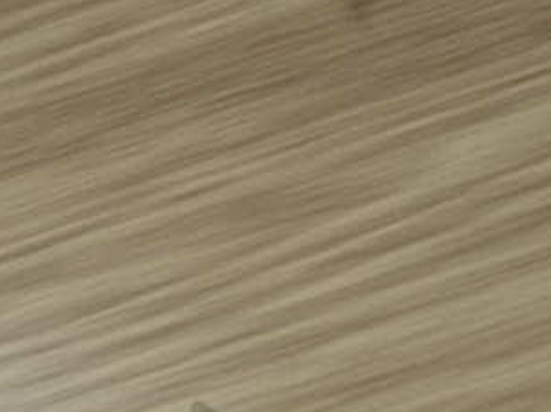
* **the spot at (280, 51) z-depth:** 11.5 in
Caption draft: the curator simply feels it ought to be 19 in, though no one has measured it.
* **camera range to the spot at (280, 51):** 11.5 in
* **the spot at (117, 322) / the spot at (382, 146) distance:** 3.9 in
